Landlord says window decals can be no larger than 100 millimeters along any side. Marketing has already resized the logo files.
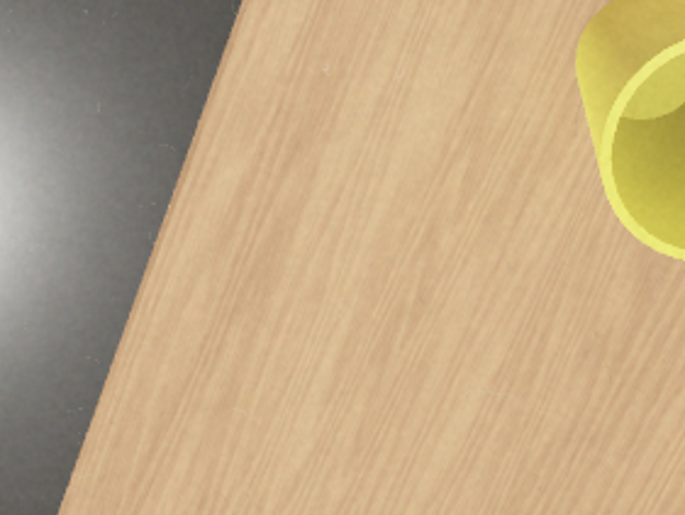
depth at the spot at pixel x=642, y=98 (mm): 417
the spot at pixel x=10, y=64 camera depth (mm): 1322
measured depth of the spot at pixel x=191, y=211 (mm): 438
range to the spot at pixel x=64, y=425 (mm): 1505
